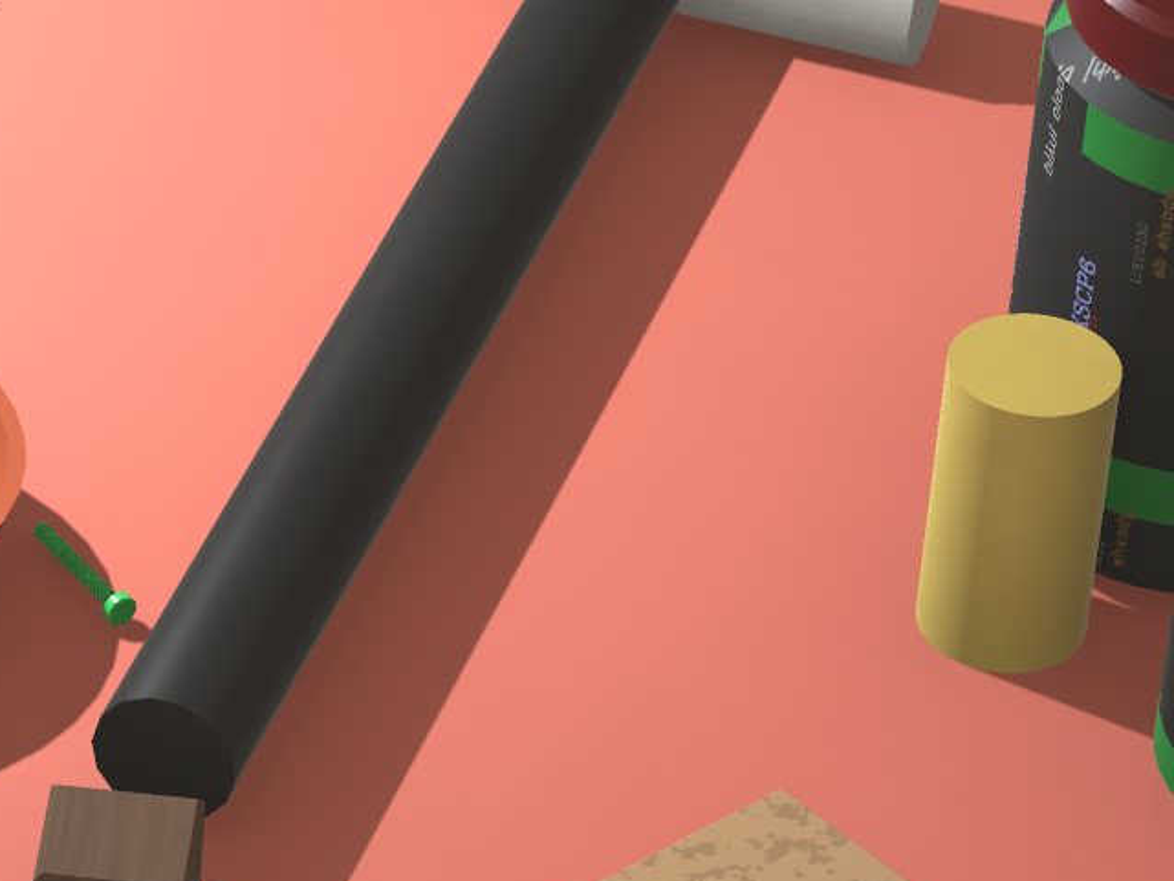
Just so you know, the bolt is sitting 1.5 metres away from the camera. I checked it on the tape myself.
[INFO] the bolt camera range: 1.5 metres
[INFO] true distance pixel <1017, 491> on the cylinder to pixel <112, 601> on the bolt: 0.15 metres
